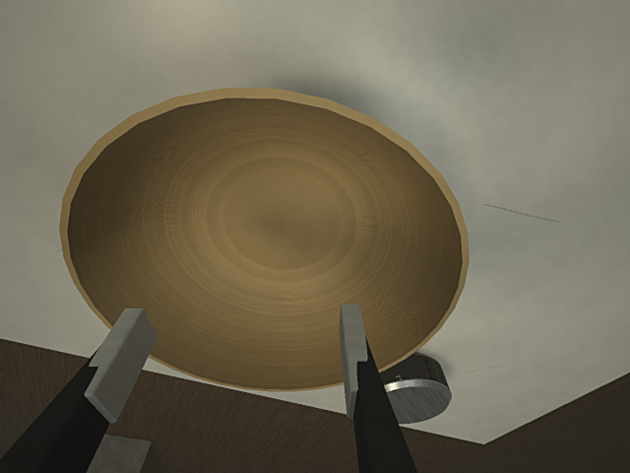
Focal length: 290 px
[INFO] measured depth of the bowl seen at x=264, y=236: 204mm
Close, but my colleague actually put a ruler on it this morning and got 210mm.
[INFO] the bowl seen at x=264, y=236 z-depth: 210mm
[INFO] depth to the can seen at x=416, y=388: 274mm
